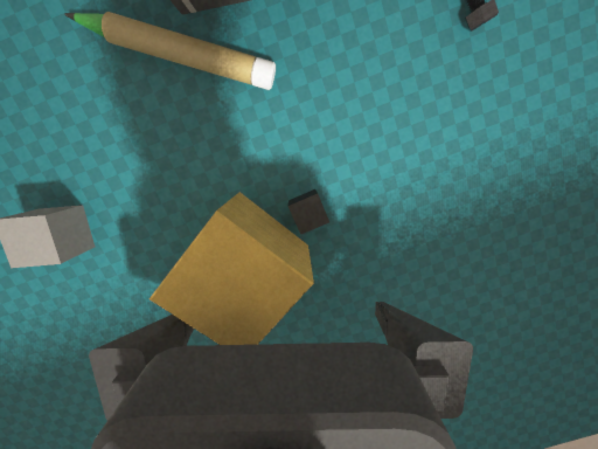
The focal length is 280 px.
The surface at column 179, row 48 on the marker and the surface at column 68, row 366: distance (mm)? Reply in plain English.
Straight-line distance, the surface at column 179, row 48 on the marker to the surface at column 68, row 366: 226 mm.

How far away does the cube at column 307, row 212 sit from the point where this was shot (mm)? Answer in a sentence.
In camera coordinates, the cube at column 307, row 212 has a depth of 156 mm.

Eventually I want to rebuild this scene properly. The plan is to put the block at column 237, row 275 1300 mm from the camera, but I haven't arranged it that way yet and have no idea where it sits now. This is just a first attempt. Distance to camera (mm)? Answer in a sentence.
The block at column 237, row 275 has a depth from the camera of 126 mm.

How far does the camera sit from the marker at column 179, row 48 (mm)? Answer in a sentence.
Measured from the camera, the marker at column 179, row 48 is 137 mm away.

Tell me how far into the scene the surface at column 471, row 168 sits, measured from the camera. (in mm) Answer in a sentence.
The range from the camera to the surface at column 471, row 168 is 169 mm.

